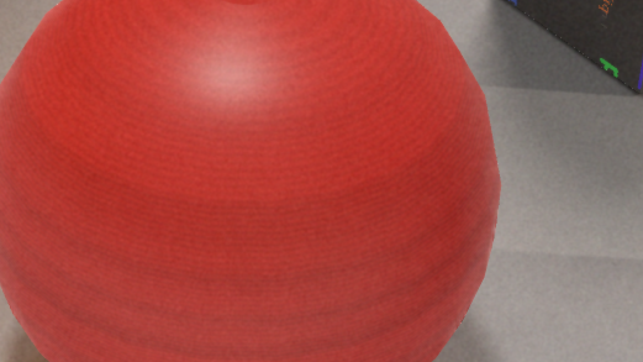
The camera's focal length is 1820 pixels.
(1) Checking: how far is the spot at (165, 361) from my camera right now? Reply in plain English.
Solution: 235 mm.
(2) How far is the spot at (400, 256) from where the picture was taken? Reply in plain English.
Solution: Close to 235 mm.
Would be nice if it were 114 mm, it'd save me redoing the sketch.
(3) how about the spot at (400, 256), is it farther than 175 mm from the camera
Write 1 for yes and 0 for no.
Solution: 1
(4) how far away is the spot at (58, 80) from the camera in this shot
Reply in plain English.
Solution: The camera is 238 mm from the spot at (58, 80).
